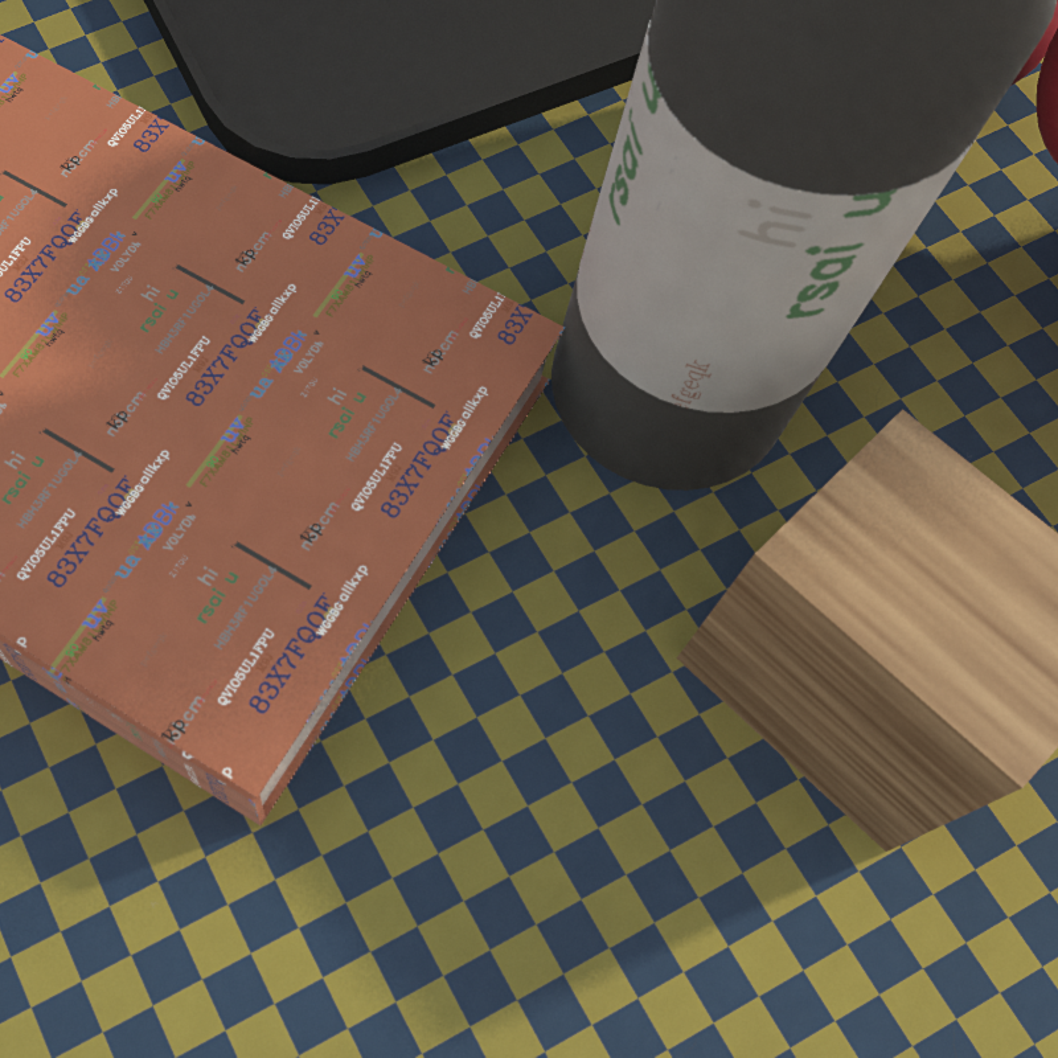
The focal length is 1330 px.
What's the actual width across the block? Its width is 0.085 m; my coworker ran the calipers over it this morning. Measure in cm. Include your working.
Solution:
Real size = 8.5 cm (your figure)
Answer: 8.5 cm
